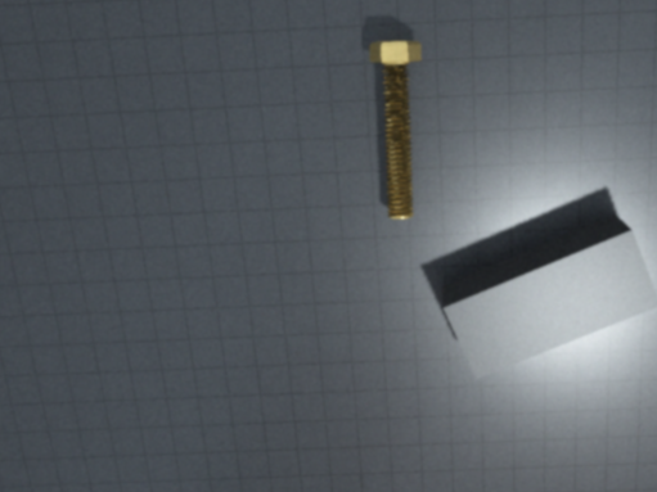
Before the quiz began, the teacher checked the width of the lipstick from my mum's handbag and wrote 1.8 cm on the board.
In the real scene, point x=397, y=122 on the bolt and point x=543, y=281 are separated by 12.3 cm, point to point.
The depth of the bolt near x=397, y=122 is 42.5 cm.
